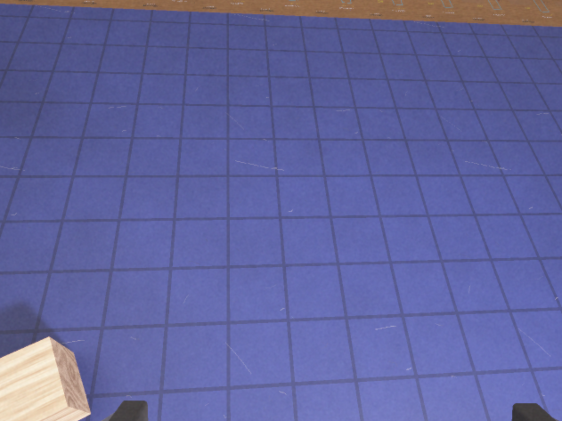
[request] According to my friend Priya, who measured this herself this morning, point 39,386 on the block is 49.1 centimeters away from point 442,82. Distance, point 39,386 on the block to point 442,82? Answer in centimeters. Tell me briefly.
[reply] The answer is 49.1 centimeters.
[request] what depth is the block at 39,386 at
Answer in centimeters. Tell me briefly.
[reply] That's 24.1 centimeters.
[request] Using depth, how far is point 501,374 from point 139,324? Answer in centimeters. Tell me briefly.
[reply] Straight line: 28.1 centimeters.
